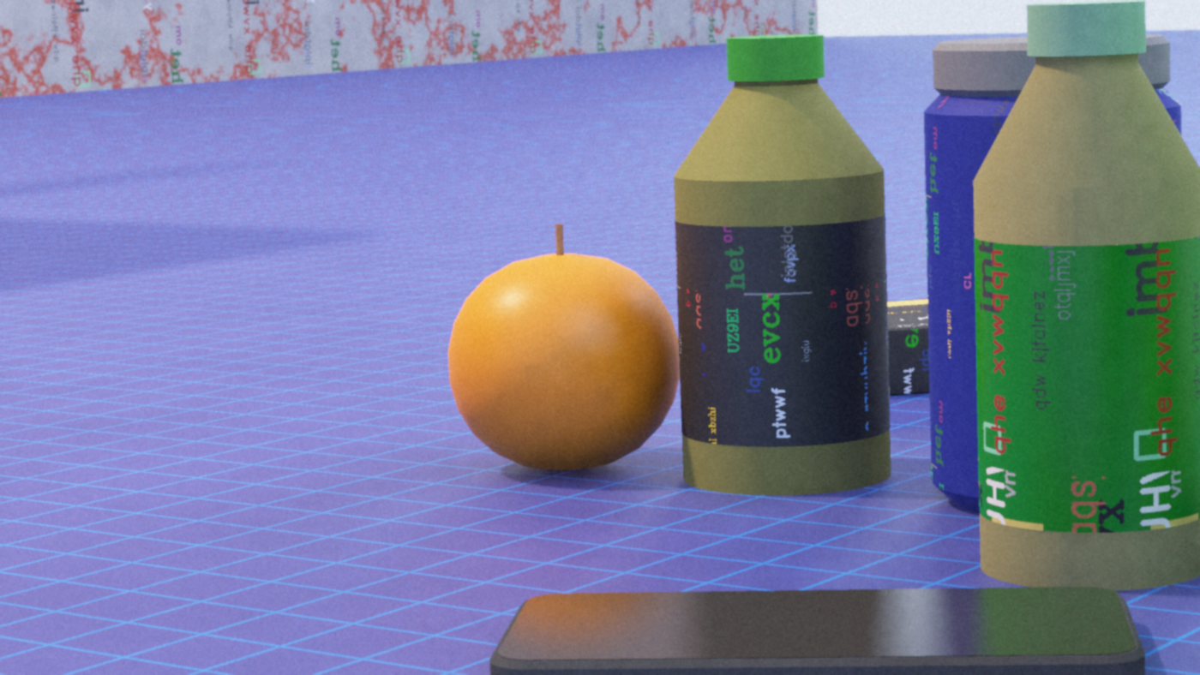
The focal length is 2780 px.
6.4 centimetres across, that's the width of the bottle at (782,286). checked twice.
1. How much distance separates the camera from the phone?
63.3 centimetres
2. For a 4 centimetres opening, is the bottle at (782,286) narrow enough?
No
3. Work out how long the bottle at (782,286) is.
13.9 centimetres
